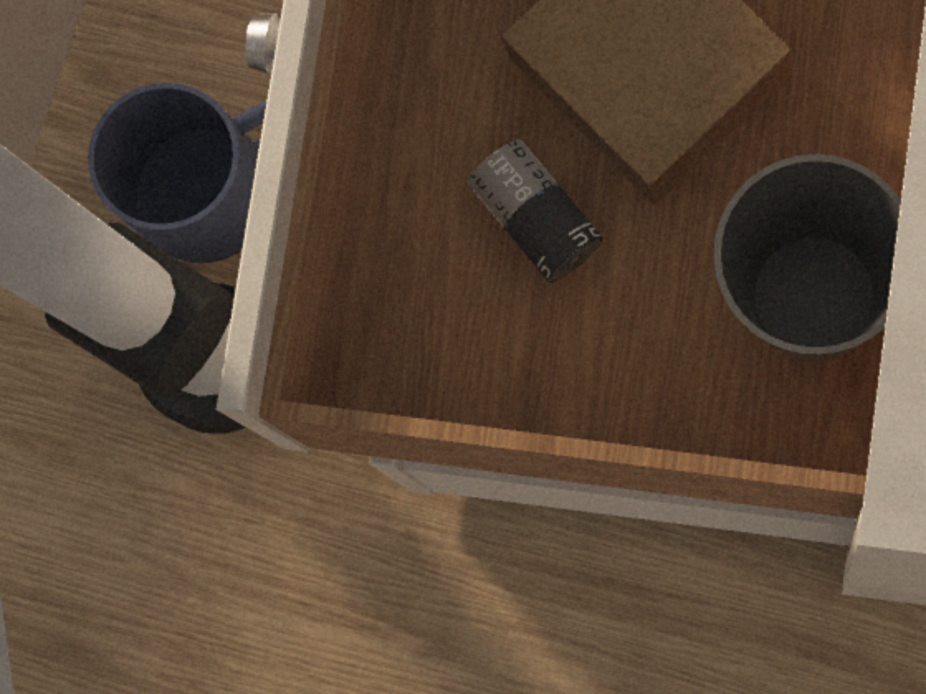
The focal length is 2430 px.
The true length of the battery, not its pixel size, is 6.5 cm.
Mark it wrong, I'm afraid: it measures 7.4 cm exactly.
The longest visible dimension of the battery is 7.4 cm.
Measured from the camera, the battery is 127.9 cm away.
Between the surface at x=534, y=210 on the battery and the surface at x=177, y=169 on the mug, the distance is 34.7 cm.
